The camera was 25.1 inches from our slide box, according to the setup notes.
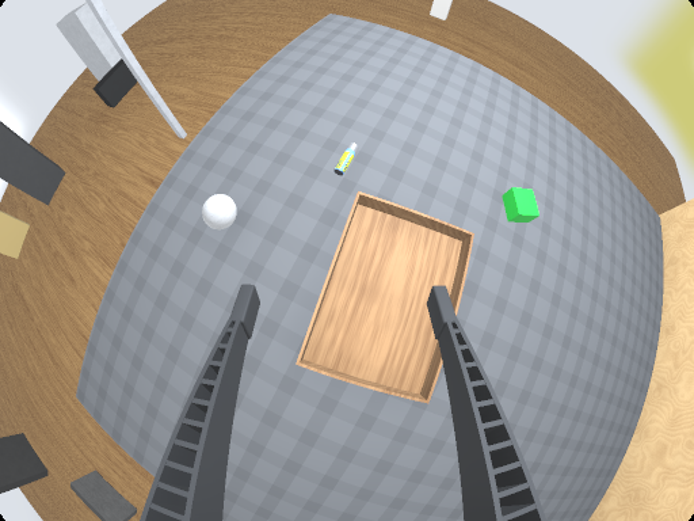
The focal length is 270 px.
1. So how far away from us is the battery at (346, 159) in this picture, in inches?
~13.3 inches.
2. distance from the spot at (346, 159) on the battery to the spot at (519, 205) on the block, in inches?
~9.9 inches.
